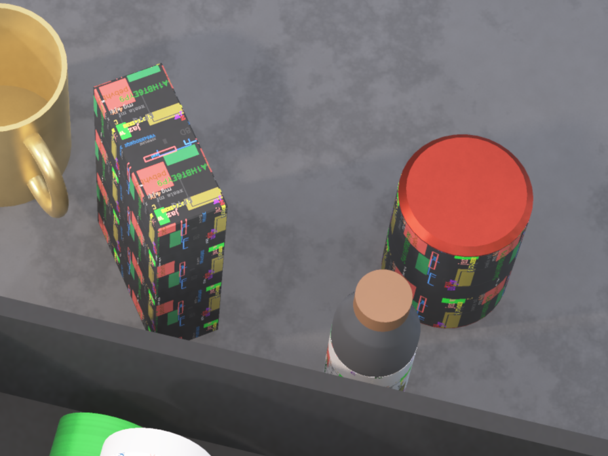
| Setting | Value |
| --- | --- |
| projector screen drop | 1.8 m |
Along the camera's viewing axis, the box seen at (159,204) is 1.27 m out.
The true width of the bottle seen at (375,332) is 0.05 m.
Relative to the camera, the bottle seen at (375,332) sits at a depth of 1.3 m.
